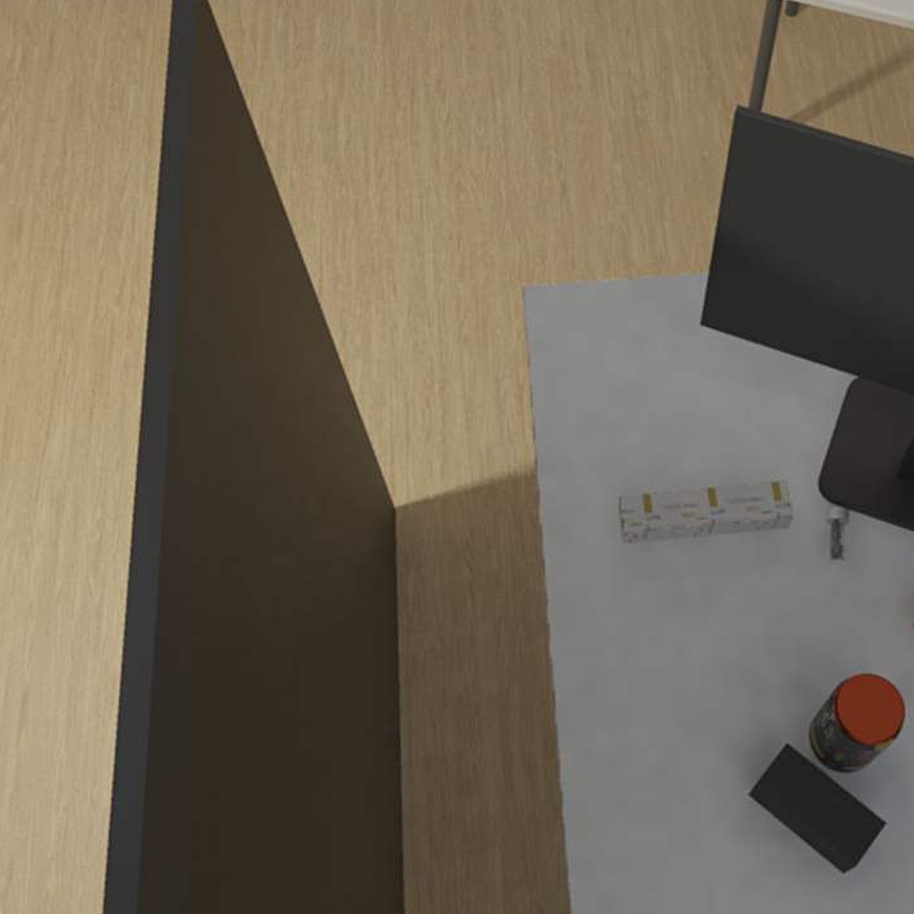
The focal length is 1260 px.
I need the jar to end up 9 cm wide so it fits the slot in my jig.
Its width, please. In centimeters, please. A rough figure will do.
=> That'd be about 7 cm.
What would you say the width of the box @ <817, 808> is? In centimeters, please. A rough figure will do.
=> Something like 7 cm.
